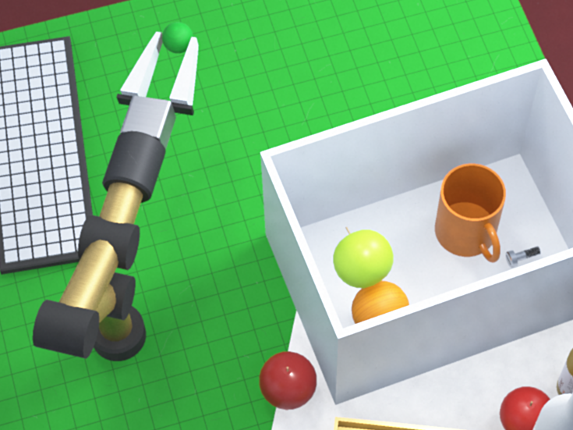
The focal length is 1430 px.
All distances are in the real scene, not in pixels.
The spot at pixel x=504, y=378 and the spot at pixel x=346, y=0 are 62 cm apart.
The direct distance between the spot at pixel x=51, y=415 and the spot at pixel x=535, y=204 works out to 70 cm.
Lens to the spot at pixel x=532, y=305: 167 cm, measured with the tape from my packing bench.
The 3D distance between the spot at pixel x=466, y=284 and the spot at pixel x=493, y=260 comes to 6 cm.
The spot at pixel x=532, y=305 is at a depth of 167 cm.
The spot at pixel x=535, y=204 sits 184 cm from the camera.
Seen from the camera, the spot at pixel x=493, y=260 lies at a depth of 175 cm.
